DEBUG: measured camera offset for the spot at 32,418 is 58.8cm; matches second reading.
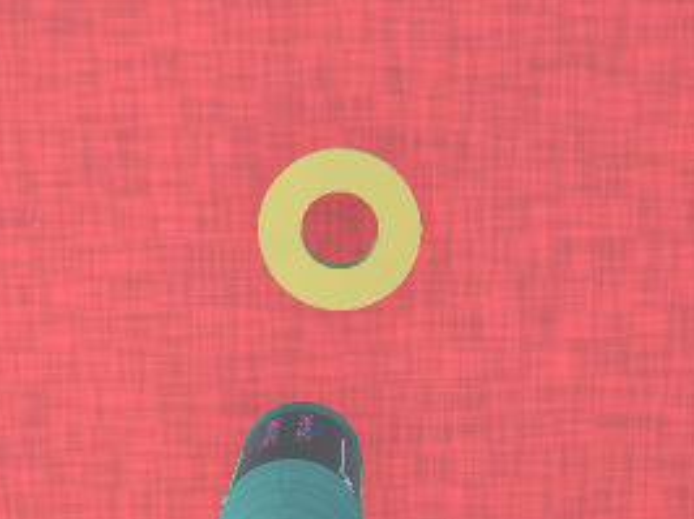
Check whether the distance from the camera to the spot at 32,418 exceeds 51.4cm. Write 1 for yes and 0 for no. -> 1
